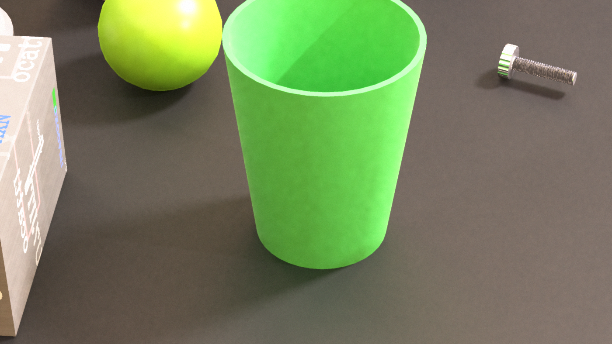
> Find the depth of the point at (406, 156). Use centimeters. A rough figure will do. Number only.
81
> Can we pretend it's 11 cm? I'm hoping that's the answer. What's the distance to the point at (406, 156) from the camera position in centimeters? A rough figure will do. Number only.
81
